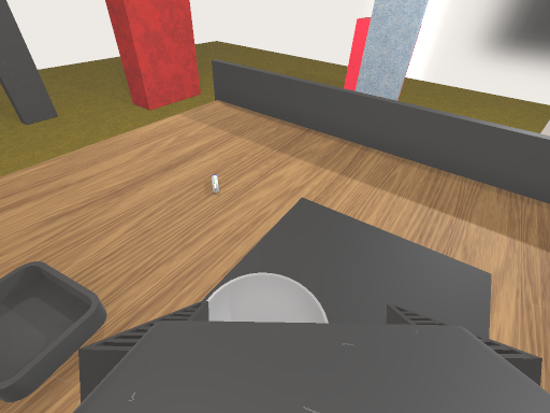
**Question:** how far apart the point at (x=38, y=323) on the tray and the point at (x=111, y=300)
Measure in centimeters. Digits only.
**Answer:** 6.9

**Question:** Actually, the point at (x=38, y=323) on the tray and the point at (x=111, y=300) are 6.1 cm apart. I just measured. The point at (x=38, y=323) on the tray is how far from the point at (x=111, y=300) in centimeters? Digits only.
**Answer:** 6.1

